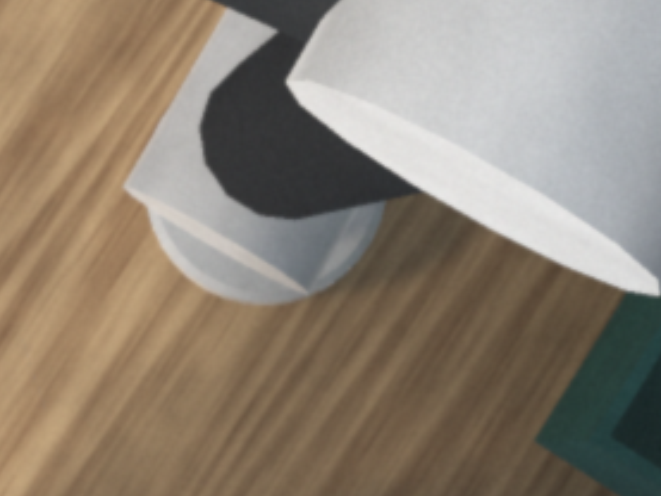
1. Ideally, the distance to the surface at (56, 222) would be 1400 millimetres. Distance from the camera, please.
1156 millimetres
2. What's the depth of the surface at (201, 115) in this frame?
950 millimetres
